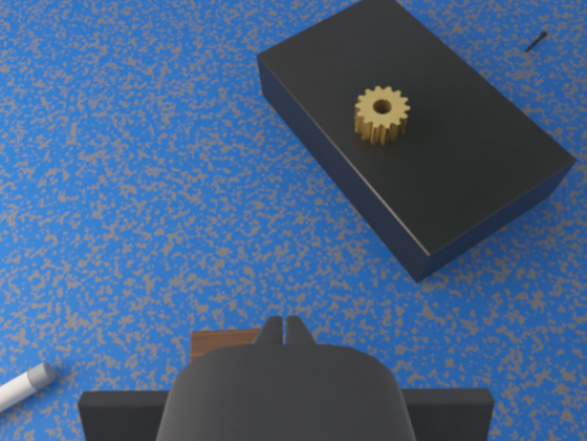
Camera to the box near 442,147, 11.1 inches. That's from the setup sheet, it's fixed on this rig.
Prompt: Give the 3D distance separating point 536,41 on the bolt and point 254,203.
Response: 8.8 inches

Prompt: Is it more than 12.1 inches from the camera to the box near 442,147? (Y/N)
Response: N

